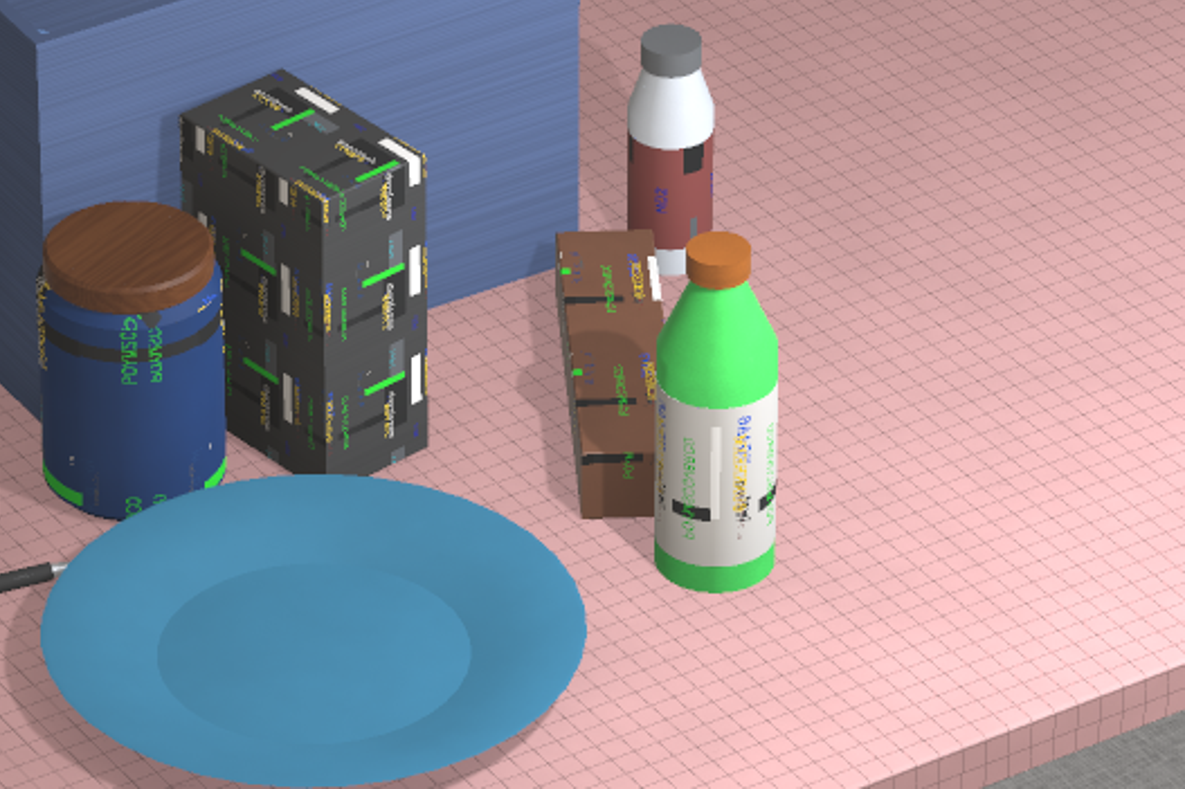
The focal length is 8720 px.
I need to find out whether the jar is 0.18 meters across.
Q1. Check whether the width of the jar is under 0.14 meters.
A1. Yes

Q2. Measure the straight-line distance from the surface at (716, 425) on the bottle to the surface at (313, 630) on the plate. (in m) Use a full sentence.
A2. The distance from the surface at (716, 425) on the bottle to the surface at (313, 630) on the plate is 0.21 meters.

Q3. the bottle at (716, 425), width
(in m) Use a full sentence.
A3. The span of the bottle at (716, 425) from edge to edge is 0.06 meters.

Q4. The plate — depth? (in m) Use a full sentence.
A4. Relative to the camera, the plate sits at a depth of 4.07 meters.

